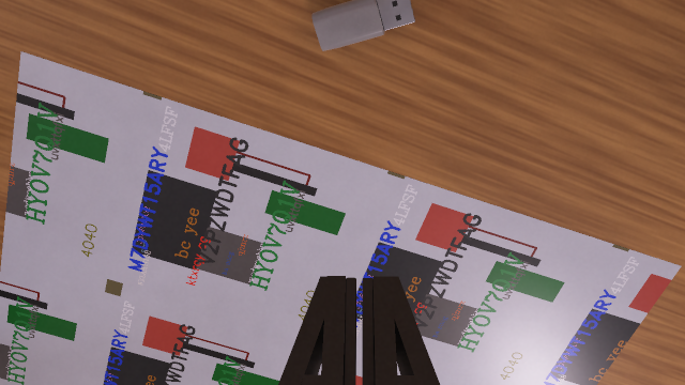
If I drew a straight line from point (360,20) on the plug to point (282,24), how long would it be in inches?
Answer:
1.3 inches.
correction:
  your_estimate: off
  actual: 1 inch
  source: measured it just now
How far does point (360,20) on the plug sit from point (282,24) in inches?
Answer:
1 inch.
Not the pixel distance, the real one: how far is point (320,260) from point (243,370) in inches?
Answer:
2.5 inches.
